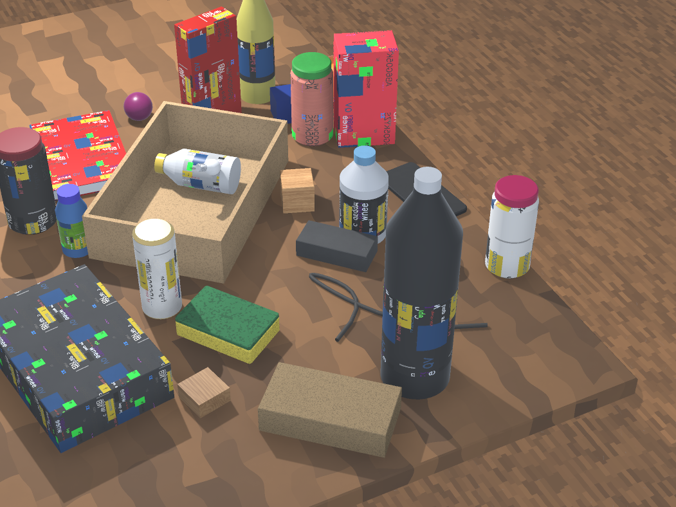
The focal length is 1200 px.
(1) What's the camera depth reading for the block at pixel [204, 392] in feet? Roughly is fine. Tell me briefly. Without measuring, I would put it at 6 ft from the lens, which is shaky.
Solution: 5 ft.
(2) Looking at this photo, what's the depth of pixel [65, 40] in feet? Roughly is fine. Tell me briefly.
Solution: 7 ft or so.
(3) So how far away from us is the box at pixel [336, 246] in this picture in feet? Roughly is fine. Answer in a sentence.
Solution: It's about 5 ft away.
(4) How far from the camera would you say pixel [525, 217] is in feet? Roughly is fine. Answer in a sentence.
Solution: It's roughly 5 ft from the lens.
